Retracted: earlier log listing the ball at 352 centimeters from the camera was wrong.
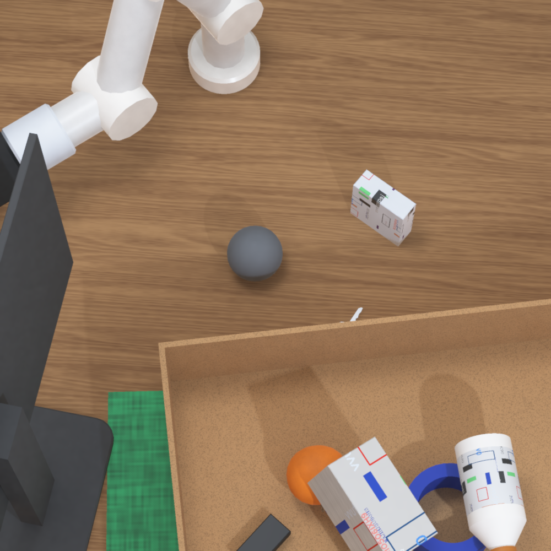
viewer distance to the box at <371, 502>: 177 centimeters.
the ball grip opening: 7 centimeters.
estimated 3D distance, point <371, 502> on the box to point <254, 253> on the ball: 35 centimeters.
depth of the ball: 196 centimeters.
